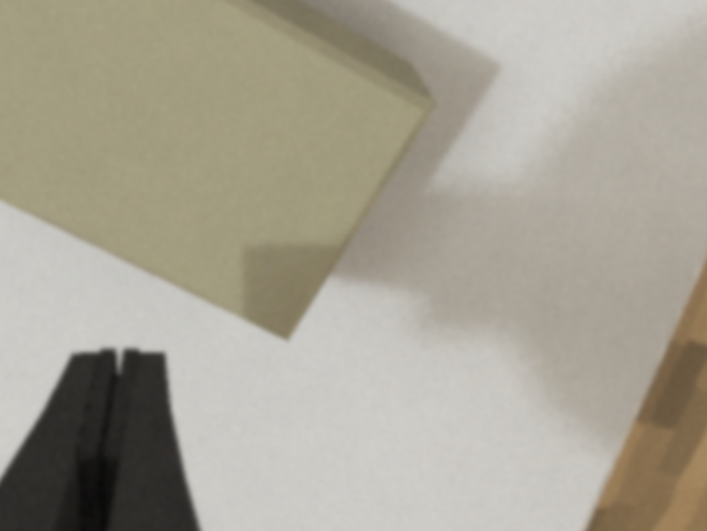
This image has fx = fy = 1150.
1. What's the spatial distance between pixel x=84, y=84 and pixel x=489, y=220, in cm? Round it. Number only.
7
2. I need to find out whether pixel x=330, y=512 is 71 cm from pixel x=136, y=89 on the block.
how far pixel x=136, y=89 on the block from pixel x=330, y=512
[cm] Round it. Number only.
9
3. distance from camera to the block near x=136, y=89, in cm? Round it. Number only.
15
